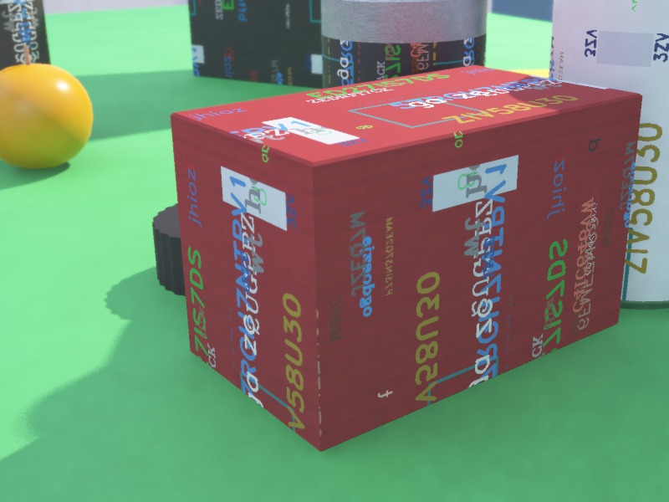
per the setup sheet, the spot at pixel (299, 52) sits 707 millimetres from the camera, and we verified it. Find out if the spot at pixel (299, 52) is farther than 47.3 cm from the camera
Yes.

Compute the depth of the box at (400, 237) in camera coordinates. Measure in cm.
23.1 cm.

